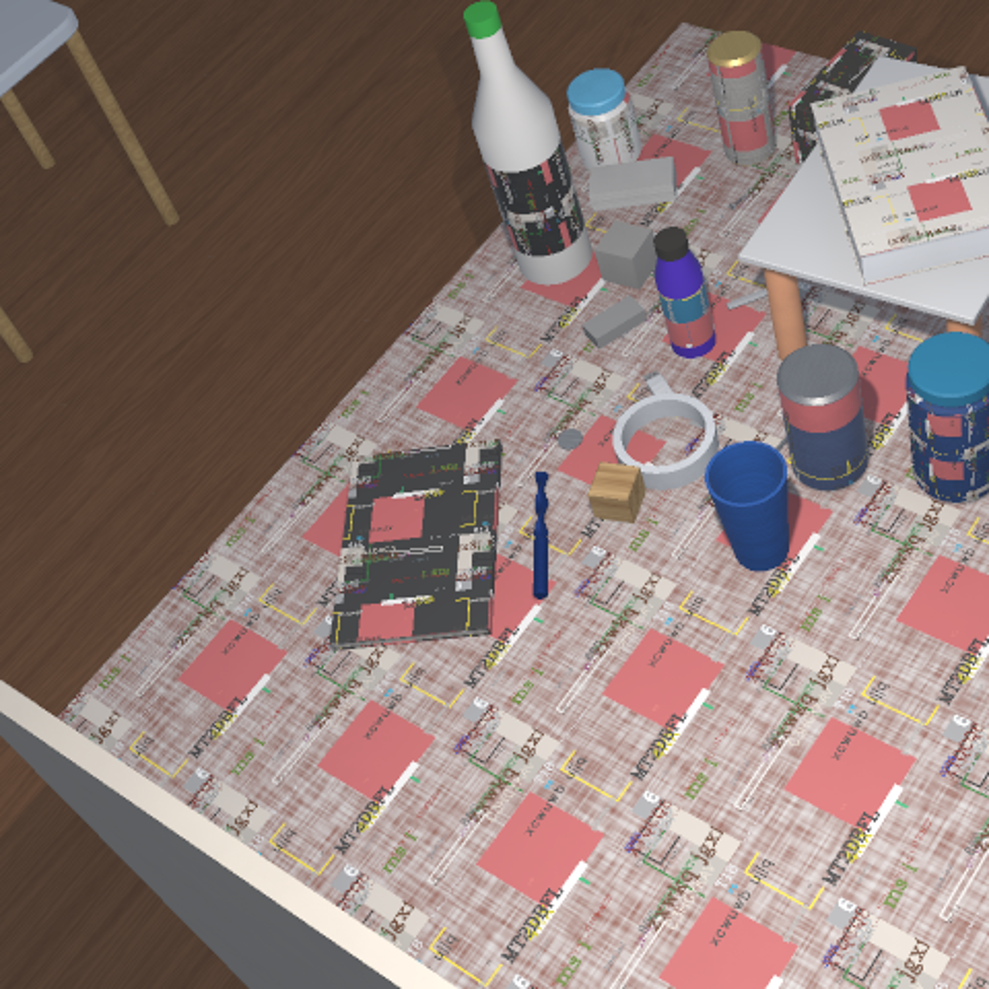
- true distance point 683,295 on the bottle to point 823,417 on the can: 0.21 m.
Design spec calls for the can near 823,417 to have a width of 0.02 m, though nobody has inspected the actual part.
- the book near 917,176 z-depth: 1.36 m.
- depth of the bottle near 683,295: 1.47 m.
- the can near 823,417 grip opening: 0.06 m.
